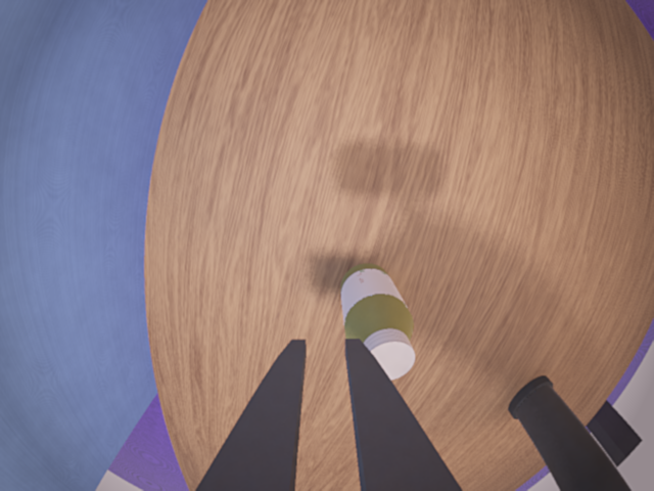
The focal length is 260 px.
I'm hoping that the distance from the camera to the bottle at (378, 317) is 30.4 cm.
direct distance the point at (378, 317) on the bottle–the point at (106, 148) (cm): 56.5
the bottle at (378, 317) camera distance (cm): 15
